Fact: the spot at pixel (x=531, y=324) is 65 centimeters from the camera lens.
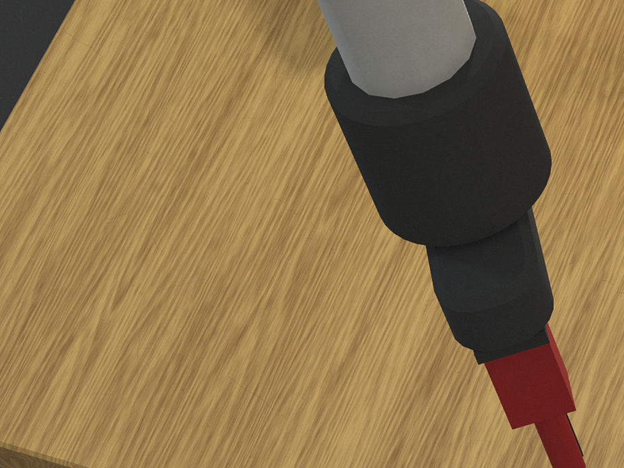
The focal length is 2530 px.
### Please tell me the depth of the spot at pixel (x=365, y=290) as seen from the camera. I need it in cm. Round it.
110 centimeters

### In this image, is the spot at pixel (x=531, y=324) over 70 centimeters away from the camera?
no

